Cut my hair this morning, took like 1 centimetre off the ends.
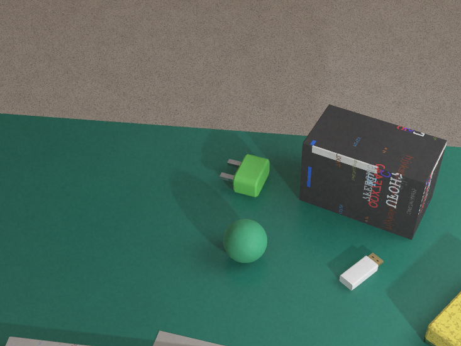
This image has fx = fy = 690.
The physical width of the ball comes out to 4.1 centimetres.
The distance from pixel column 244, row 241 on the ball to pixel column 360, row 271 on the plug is 11.4 centimetres.
